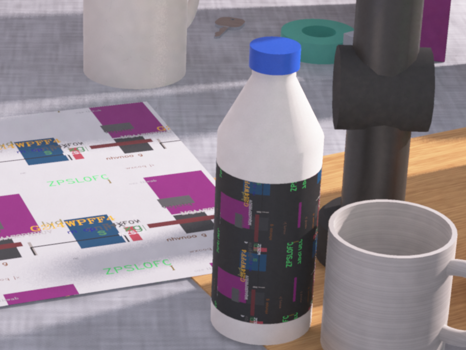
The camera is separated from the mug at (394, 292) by 90.3 centimetres.
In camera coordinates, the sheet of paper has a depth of 111.6 centimetres.
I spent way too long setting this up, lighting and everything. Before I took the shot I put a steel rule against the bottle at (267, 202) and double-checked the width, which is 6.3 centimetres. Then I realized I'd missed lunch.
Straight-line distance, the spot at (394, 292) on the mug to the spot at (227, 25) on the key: 62.4 centimetres.
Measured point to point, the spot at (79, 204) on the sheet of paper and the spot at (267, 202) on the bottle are 24.7 centimetres apart.
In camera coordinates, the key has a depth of 148.2 centimetres.
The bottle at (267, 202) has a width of 6.3 centimetres.
